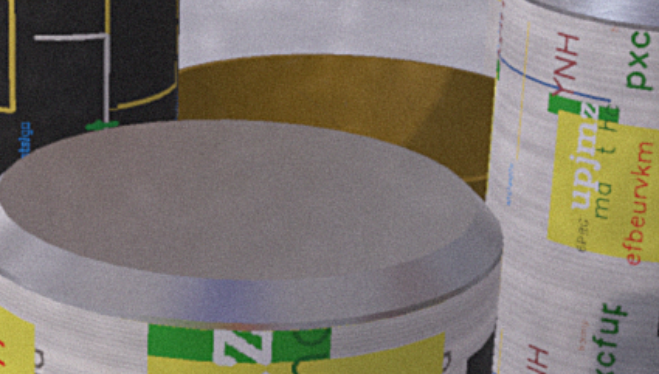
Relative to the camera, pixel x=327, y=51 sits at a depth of 75.7 centimetres.
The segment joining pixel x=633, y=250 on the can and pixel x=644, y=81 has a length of 3.2 centimetres.
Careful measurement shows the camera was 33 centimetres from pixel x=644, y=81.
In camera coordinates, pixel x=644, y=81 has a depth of 33 centimetres.
